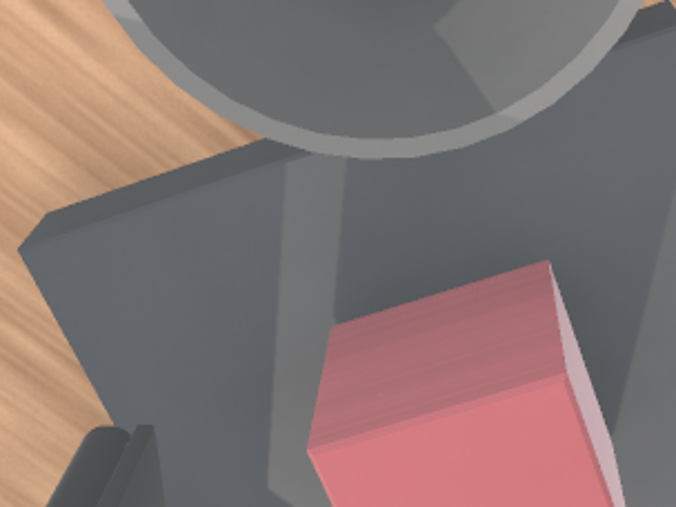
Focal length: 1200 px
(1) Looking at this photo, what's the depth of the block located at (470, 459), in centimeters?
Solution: 20.5 centimetres
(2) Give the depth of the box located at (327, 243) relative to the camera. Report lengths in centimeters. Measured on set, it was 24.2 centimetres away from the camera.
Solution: 24.2 centimetres
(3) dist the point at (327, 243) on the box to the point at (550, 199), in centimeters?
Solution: 4.5 centimetres
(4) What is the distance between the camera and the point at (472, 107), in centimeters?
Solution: 17.3 centimetres
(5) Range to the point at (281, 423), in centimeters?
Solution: 26.1 centimetres
